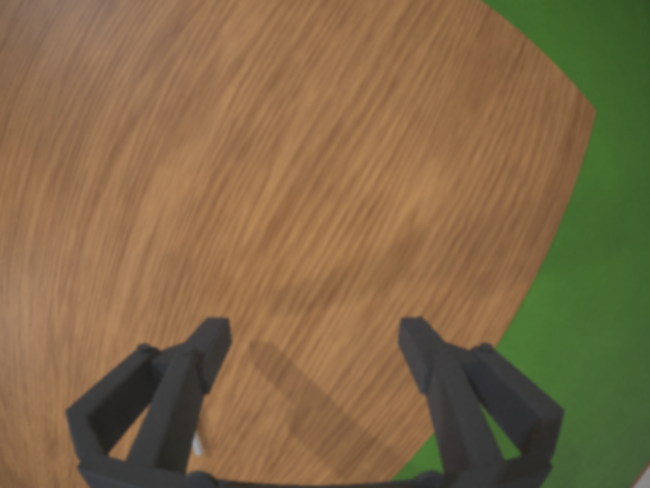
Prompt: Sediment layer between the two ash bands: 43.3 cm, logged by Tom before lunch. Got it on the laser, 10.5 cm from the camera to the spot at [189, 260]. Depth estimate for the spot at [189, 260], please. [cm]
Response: 10.5 cm.

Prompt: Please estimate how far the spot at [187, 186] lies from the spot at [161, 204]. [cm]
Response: Approx. 1.2 cm.

